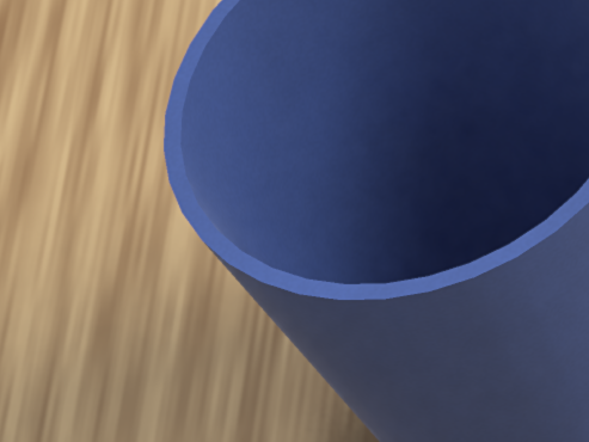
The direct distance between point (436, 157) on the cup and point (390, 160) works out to 0.9 cm.
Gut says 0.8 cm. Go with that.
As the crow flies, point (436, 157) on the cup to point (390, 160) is 0.9 cm.
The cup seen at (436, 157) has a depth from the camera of 68.7 cm.
